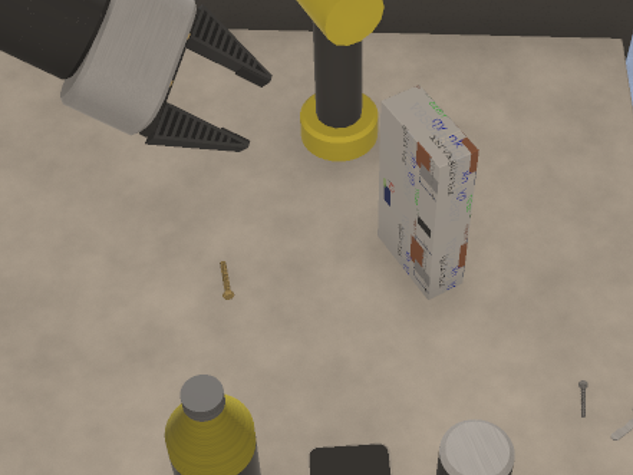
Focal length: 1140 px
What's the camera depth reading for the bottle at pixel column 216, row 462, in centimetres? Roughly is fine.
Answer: 80 centimeters
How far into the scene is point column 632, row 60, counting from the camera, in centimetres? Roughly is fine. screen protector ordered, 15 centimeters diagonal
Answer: 234 centimeters
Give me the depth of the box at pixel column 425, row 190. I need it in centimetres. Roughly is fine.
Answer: 95 centimeters
